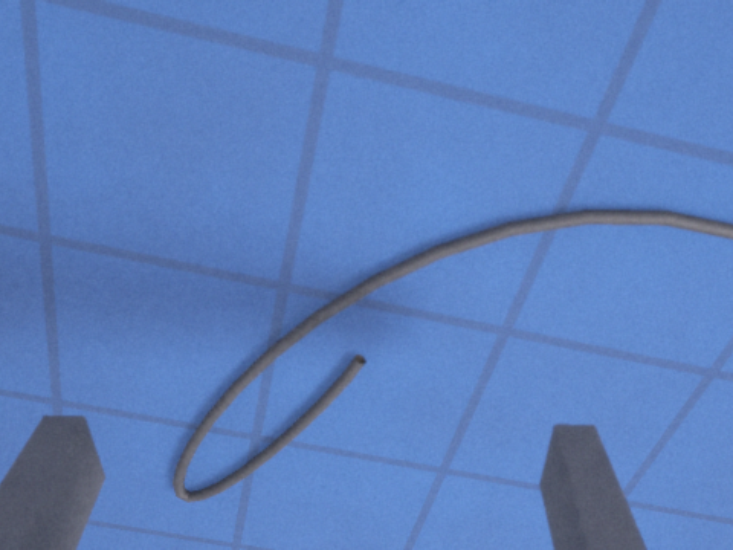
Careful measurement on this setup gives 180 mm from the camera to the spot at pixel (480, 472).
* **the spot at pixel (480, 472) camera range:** 180 mm
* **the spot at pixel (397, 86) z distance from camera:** 120 mm
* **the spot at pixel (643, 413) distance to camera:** 164 mm
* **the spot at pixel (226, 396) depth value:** 164 mm
